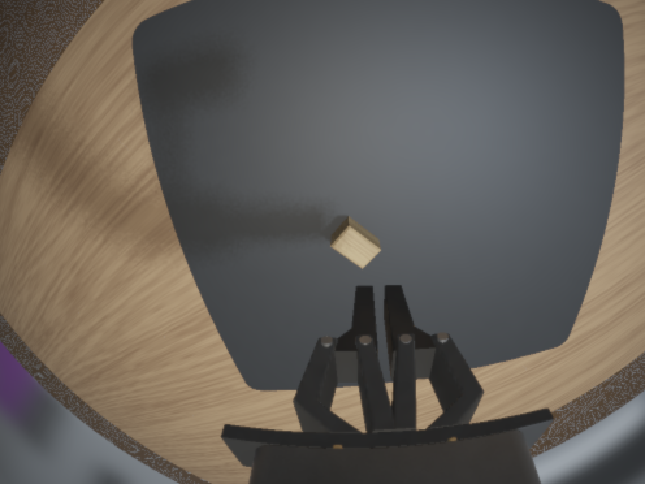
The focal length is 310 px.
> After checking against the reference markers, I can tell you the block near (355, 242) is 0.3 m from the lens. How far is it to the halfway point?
0.15 m.
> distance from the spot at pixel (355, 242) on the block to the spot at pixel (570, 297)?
0.359 m.
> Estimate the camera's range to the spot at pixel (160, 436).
0.63 m.
